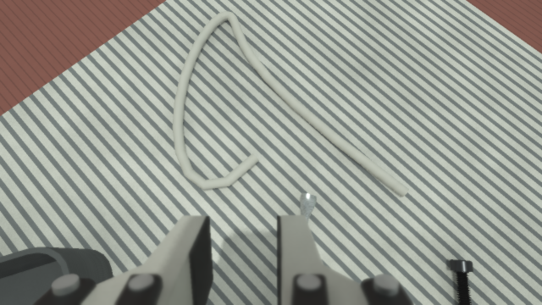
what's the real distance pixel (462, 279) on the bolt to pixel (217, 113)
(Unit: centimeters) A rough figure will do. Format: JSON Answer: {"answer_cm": 19}
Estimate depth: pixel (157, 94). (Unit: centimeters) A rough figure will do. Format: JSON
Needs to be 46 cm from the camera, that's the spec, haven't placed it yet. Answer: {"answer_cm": 23}
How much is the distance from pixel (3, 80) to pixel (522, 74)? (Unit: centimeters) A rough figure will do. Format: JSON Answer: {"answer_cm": 138}
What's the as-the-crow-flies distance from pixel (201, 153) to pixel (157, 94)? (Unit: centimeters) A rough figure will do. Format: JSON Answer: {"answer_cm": 6}
